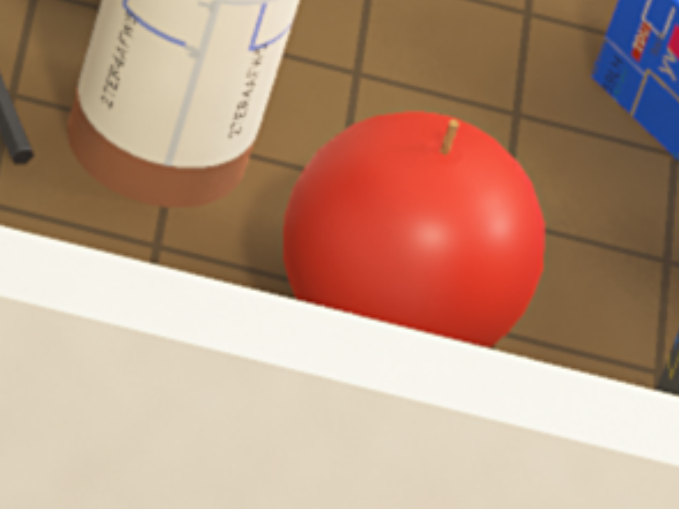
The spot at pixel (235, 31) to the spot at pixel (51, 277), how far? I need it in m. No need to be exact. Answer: approx. 0.38 metres
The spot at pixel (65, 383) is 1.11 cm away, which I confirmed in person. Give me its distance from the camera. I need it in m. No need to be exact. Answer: About 1.11 metres, going by the photo. Is 1.11 cm a typo?
